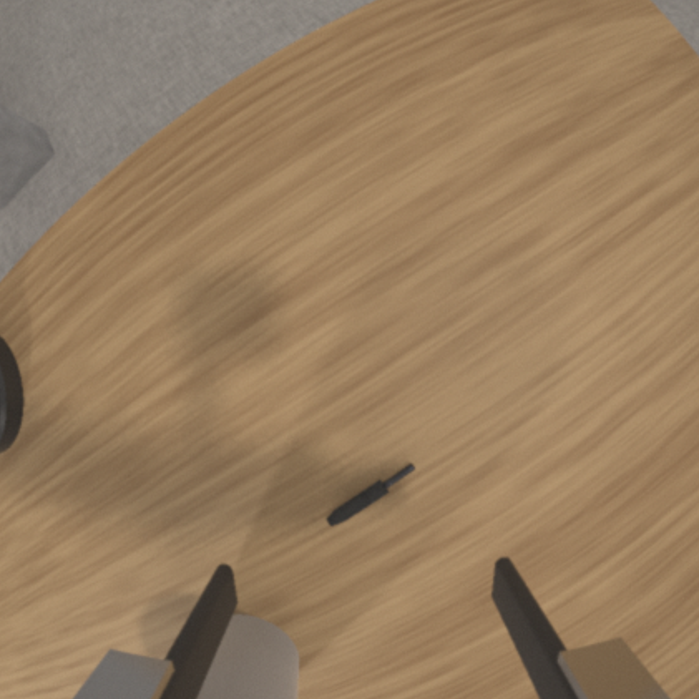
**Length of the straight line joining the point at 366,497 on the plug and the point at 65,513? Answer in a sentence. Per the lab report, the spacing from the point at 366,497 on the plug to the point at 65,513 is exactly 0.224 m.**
A string stretched from the point at 366,497 on the plug to the point at 65,513 would measure 0.224 m.

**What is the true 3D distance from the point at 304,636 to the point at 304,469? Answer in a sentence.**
The point at 304,636 and the point at 304,469 are 0.123 m apart.

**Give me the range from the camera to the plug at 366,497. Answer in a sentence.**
Seen from the camera, the plug at 366,497 lies at a depth of 0.245 m.

